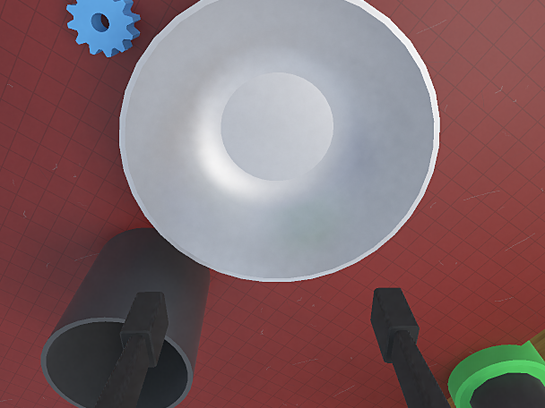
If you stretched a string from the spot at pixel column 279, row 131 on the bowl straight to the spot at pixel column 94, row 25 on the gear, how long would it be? 12.3 cm
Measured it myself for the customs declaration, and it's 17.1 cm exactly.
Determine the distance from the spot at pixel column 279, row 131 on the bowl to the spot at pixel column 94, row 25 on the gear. 17.1 cm
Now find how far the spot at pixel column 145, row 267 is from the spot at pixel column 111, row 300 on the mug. 4.8 cm
